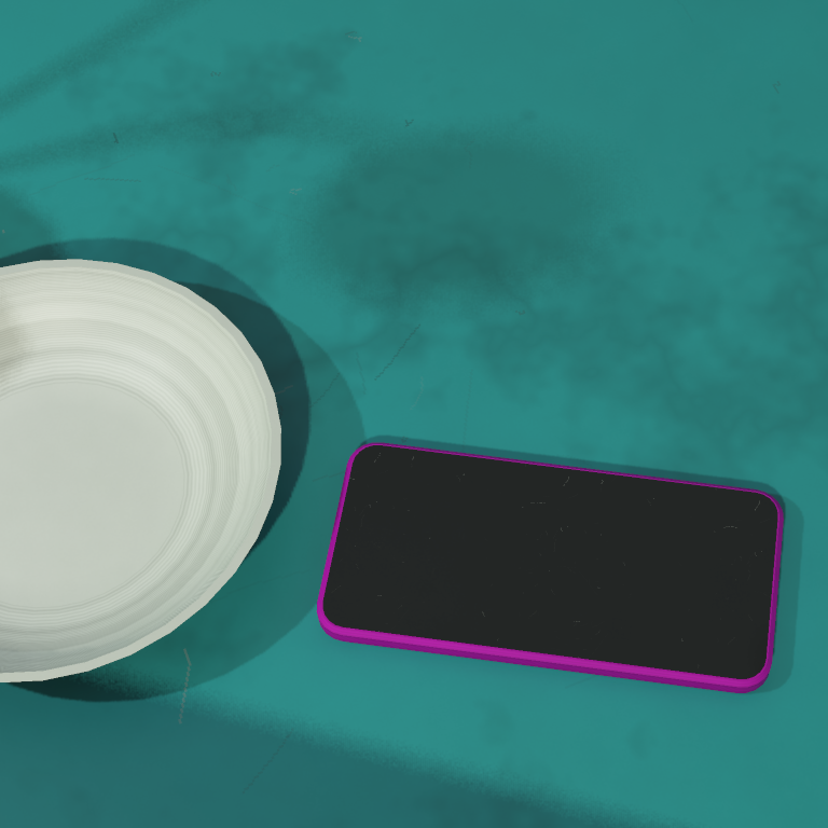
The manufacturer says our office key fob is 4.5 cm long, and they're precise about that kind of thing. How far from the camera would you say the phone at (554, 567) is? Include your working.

Physical size: about 14.2 cm
Edge pixels: (331, 536), (777, 595)
Size in the image = sqrt((777 - 331)^2 + (595 - 536)^2) = 450 px
Focal length: about 1850 px
Distance = focal length * physical size / size in the image = 1850 * 14.2 / 450 = 58.4 cm
